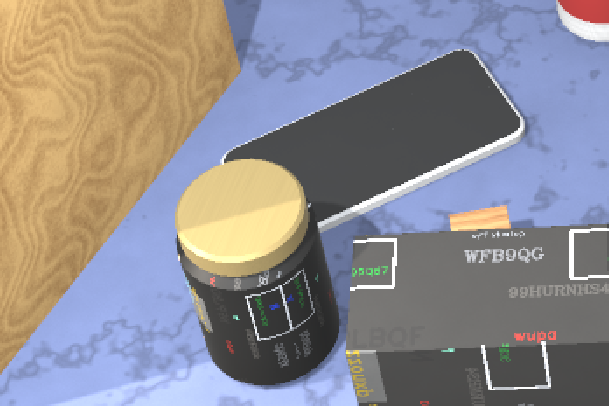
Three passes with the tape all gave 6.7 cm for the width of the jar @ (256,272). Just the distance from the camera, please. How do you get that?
Physical span = 6.7 cm (your figure)
Edge pixels: (191, 292), (322, 251)
Span in pixels = sqrt((322 - 191)**2 + (292 - 251)**2) = 137 px
Focal length ~ 2340 px
Distance from the camera = focal length * physical span / span in pixels = 2340 * 6.7 / 137 = 114.4 cm
